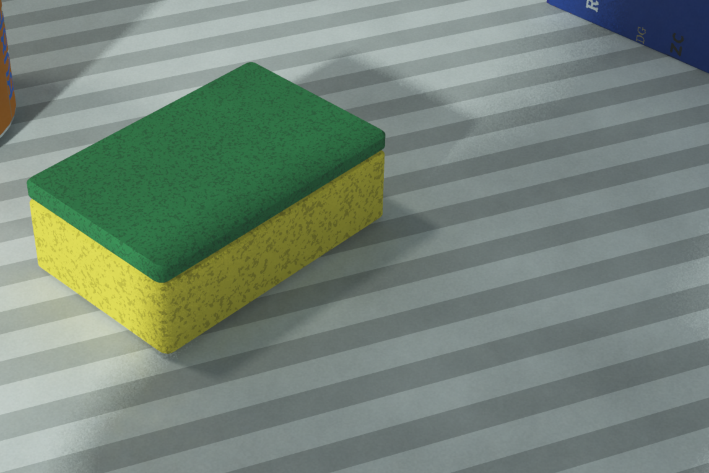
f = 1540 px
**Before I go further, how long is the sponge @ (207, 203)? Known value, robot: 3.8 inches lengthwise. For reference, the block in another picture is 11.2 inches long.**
3.8 inches

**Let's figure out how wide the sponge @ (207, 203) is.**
~2.6 inches

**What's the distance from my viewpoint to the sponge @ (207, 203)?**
~16.7 inches

